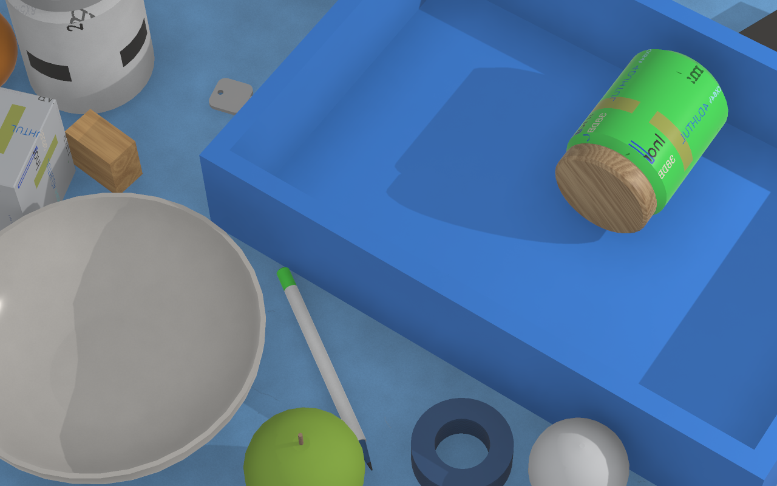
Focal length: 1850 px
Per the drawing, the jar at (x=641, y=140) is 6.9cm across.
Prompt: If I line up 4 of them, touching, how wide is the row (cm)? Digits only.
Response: 27.6

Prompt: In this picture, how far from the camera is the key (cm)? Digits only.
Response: 121.7

